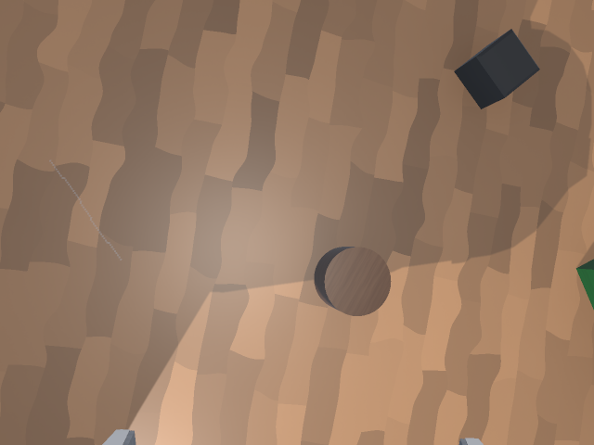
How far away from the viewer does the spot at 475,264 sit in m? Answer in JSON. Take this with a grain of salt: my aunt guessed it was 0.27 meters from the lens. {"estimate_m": 0.249}
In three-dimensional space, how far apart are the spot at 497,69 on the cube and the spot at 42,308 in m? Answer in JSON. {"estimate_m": 0.226}
